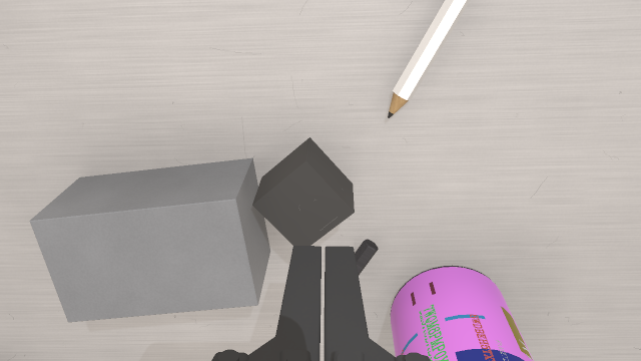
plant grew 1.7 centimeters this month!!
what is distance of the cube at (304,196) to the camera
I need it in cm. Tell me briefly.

Looks like 20.3 centimeters.

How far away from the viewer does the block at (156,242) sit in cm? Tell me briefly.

The depth is 19.7 centimeters.

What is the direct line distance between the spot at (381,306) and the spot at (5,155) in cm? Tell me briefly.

The distance is about 18.1 centimeters.

